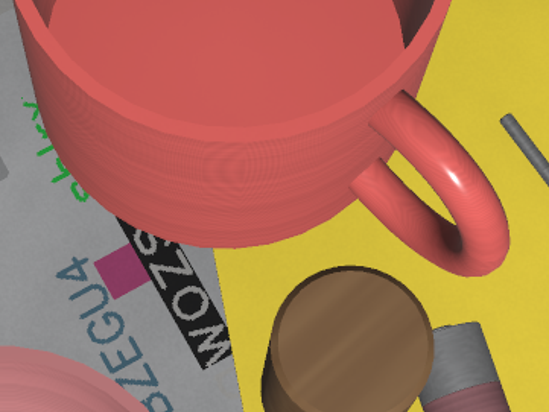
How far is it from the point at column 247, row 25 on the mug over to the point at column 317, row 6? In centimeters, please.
1.7
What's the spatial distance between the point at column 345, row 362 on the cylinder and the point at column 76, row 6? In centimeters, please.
12.3
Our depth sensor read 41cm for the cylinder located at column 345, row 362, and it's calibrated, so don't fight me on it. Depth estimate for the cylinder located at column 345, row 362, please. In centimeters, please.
41
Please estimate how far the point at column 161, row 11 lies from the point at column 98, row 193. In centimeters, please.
4.9
